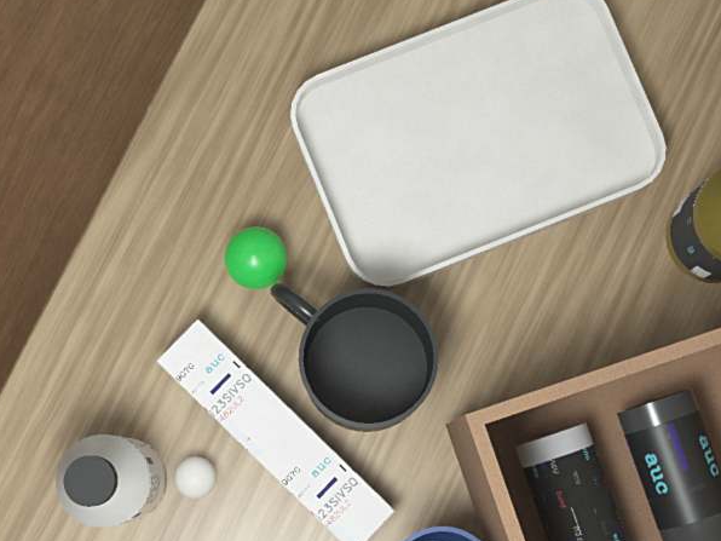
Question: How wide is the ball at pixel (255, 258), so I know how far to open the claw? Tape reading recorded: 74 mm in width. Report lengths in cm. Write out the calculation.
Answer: Physical span ≈ 7.4 cm (your figure)
There's nothing to calculate: the width is 7.4 cm.
